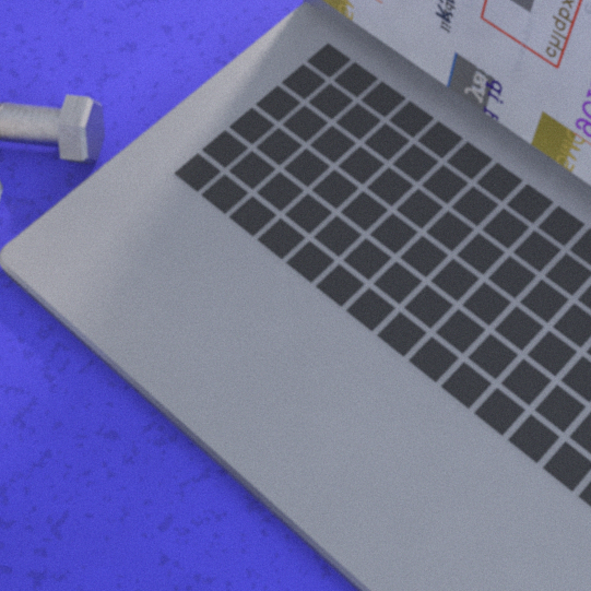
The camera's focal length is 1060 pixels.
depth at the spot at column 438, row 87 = 54.2 cm
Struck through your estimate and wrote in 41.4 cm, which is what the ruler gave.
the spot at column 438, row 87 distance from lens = 41.4 cm
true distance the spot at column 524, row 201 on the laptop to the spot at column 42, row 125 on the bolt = 18.2 cm
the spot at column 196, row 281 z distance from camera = 38.2 cm
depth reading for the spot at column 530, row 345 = 36.2 cm
